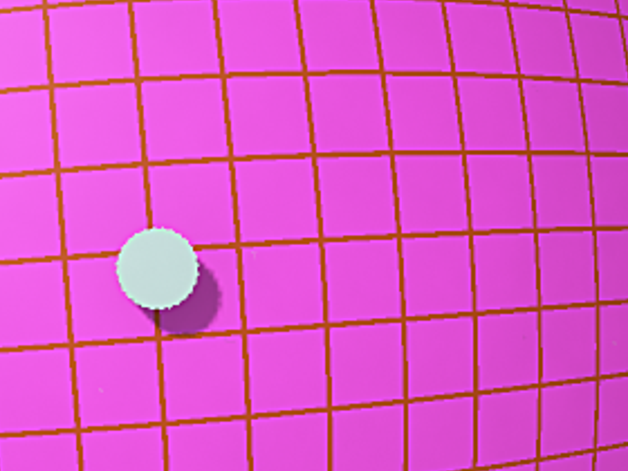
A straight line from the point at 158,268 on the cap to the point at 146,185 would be 3.8 cm long.
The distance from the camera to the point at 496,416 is 32.3 cm.
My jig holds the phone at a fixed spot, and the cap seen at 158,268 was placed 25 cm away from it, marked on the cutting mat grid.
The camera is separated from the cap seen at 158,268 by 25 cm.
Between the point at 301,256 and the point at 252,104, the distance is 6 cm.
